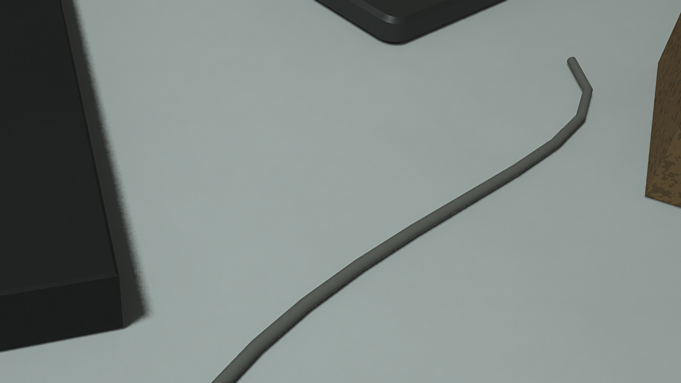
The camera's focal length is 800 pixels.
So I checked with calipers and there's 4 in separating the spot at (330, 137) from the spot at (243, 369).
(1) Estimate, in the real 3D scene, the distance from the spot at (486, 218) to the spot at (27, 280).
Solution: 5.4 in
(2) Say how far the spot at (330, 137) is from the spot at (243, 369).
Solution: 4 in
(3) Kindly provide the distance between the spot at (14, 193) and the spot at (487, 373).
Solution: 5.1 in
